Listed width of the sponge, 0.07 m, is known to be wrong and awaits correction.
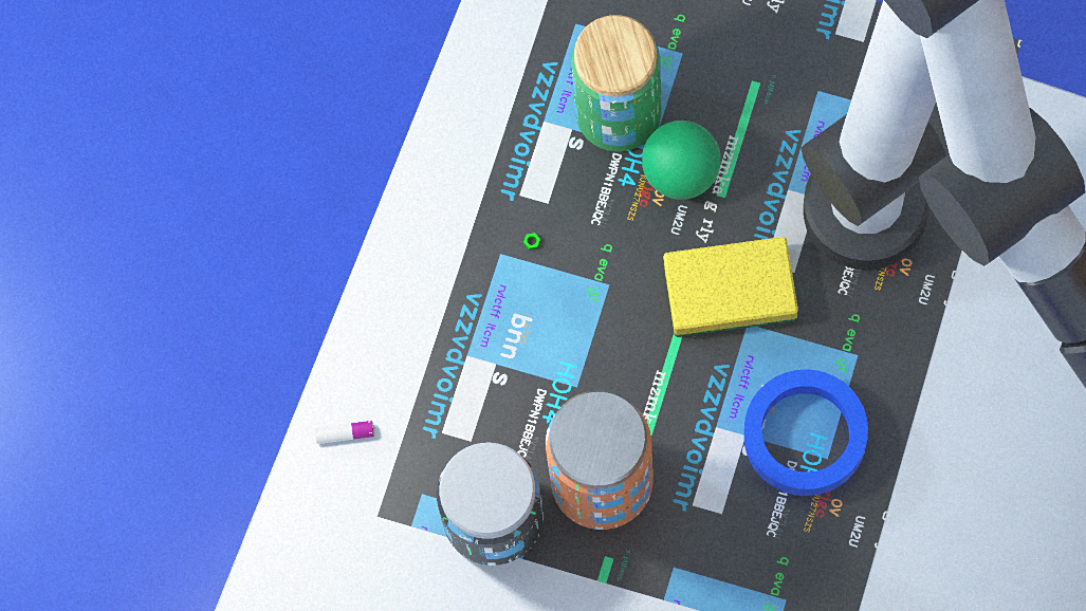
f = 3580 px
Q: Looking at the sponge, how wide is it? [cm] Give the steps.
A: Depth ≈ 309.2 cm
Endpoints: (725, 245), (736, 328)
Size in the image = √((736 − 725)² + (328 − 245)²) = 84 px
True size = depth × size in the image ÷ focal length = 309.2 × 84 ÷ 3580 = 7.3 cm
